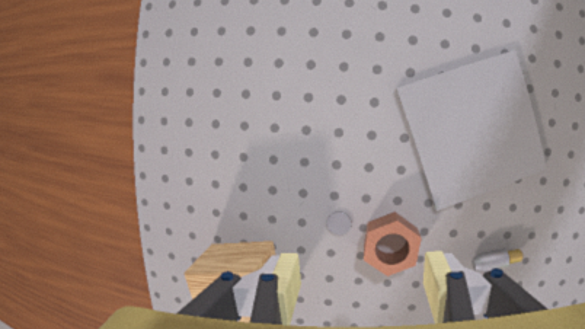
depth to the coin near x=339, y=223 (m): 0.258
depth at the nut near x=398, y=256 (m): 0.247
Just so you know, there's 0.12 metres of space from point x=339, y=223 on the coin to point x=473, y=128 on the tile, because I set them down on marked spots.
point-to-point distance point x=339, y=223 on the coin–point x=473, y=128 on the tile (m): 0.12
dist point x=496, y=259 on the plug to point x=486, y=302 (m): 0.155
